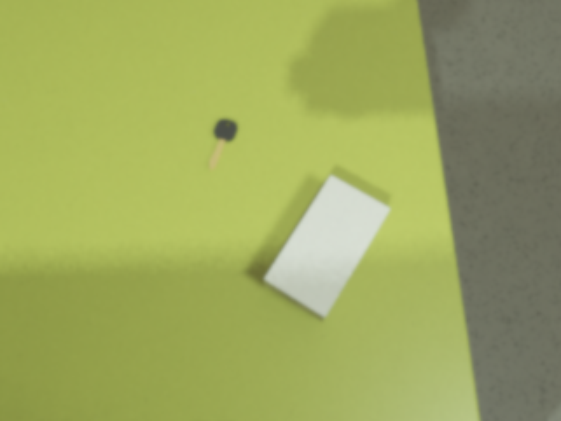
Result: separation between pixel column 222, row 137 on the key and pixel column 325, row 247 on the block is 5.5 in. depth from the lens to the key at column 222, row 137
around 19.8 in
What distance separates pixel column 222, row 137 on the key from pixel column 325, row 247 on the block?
5.5 in
